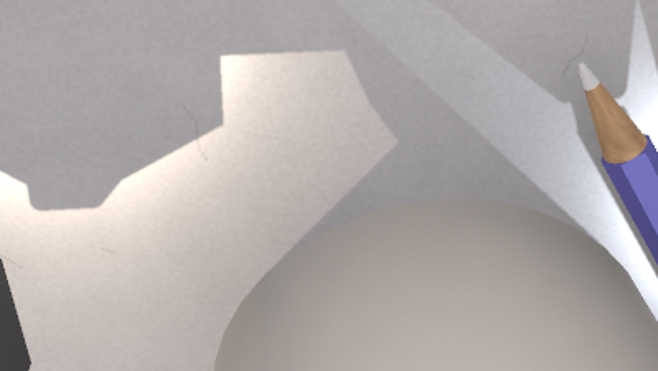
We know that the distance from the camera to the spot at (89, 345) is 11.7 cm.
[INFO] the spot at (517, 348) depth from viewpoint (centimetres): 8.5
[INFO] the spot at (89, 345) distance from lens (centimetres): 11.7
